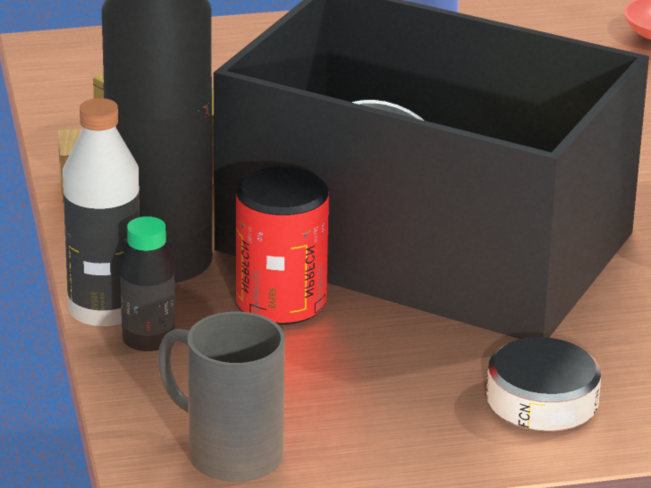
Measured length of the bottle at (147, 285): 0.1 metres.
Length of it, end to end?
0.1 metres
